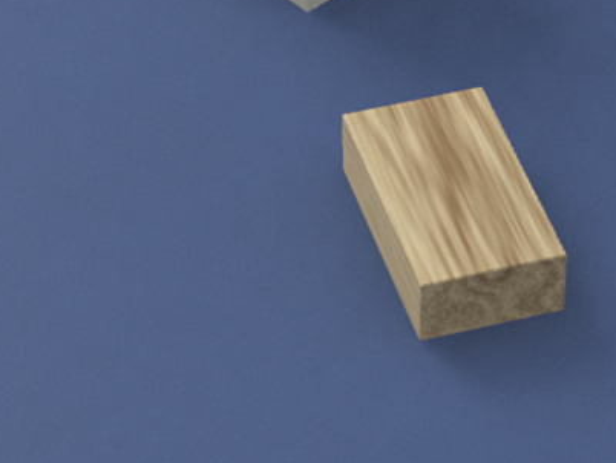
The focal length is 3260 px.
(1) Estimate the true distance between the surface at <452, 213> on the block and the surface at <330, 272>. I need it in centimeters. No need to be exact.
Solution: Approximately 3cm.
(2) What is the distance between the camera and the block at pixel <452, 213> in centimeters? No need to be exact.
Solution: Approximately 76cm.
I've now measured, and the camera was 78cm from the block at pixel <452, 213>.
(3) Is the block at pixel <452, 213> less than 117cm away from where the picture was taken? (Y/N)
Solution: Y.
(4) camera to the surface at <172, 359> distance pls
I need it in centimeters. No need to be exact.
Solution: Approximately 77cm.
